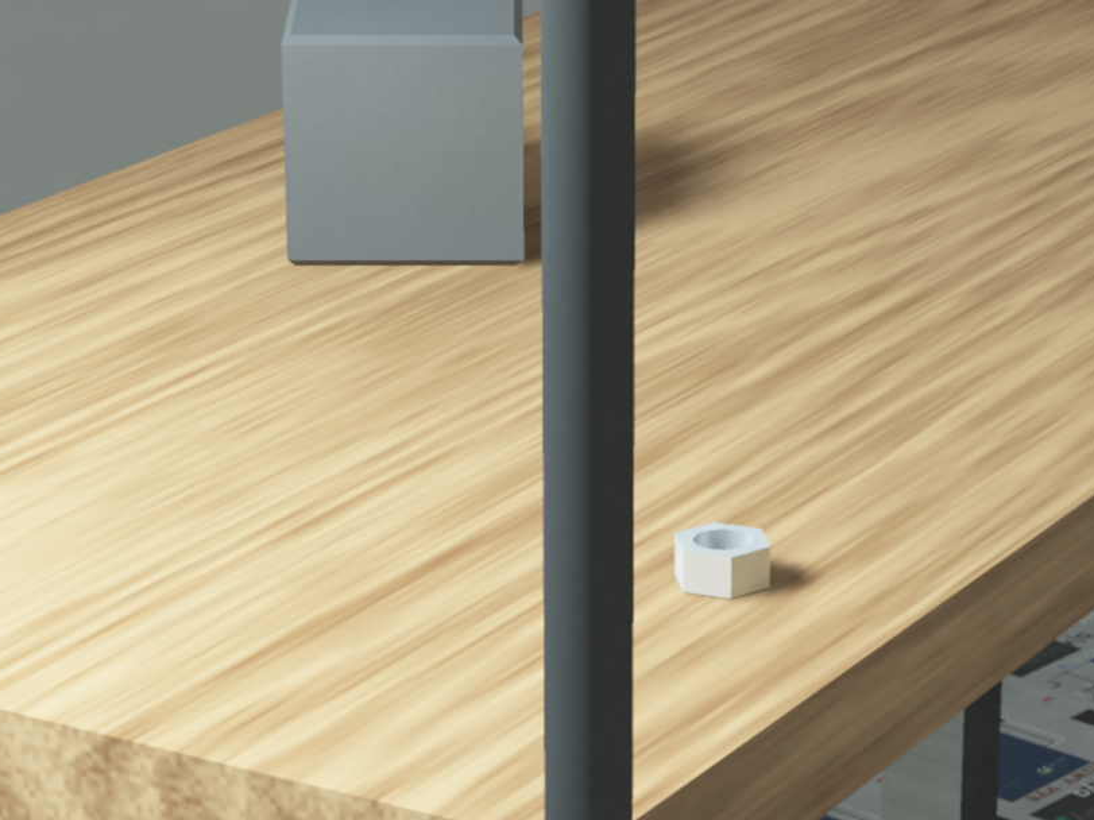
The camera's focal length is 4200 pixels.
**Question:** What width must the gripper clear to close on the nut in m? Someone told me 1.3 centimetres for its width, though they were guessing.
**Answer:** Approximately 0.01m.

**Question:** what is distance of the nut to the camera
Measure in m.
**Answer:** Approximately 0.456m.

